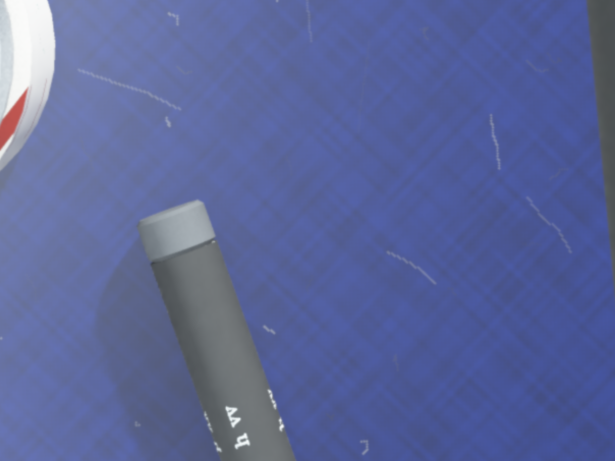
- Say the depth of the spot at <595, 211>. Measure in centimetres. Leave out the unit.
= 83.1
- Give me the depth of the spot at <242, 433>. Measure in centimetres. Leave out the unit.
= 81.5
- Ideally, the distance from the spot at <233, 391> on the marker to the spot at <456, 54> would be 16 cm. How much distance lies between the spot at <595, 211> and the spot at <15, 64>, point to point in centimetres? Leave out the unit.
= 18.3
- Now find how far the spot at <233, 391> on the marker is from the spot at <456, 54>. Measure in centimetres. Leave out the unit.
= 9.5
